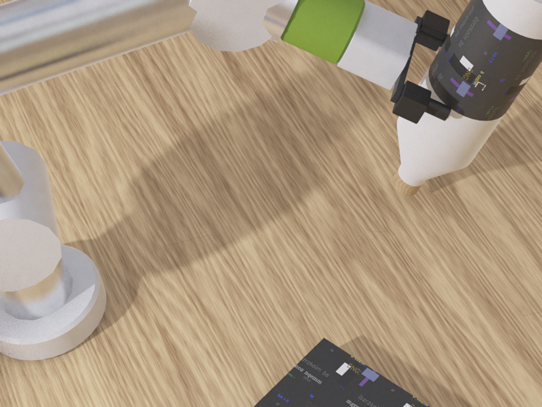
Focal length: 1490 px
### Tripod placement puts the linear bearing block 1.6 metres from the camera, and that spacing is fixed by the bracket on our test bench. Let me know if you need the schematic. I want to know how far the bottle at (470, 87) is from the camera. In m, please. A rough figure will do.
Relative to the camera, the bottle at (470, 87) sits at a depth of 1.4 metres.

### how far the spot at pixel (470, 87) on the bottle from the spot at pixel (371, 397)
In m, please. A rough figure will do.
Straight-line distance, the spot at pixel (470, 87) on the bottle to the spot at pixel (371, 397): 0.3 metres.

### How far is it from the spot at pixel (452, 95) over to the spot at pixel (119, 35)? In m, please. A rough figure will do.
The distance from the spot at pixel (452, 95) to the spot at pixel (119, 35) is 0.3 metres.

